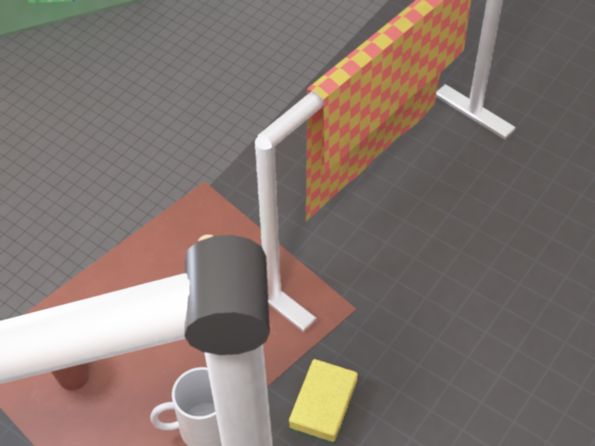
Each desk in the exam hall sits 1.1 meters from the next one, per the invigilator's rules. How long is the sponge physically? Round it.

about 0.1 meters

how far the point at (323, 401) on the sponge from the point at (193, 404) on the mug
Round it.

about 0.2 meters

